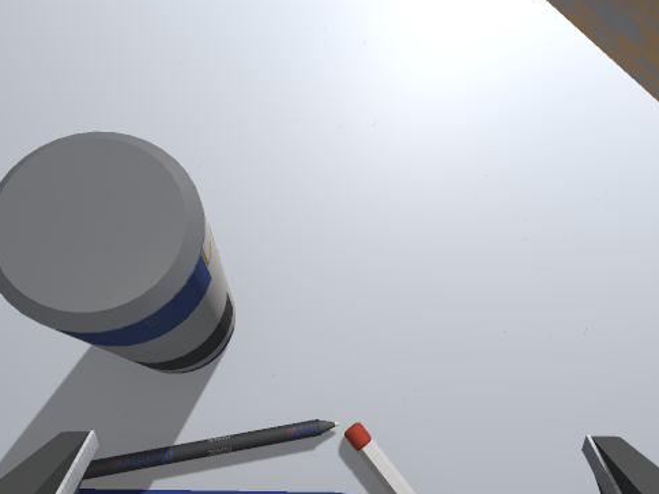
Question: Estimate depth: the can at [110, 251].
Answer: about 12.9 cm

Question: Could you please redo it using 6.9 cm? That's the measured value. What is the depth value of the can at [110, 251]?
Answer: 6.9 cm

